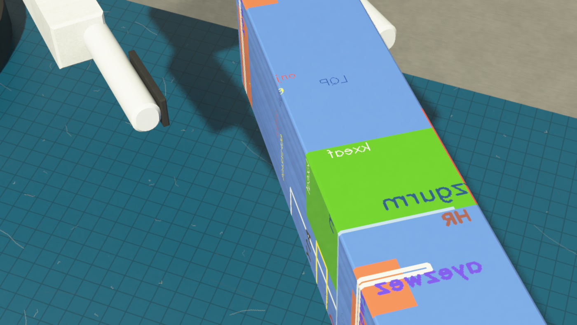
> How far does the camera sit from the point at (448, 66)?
172.7 centimeters
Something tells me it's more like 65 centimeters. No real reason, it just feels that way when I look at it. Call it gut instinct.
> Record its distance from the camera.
172.7 centimeters
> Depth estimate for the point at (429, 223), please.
25 centimeters
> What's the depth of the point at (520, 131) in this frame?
59.5 centimeters
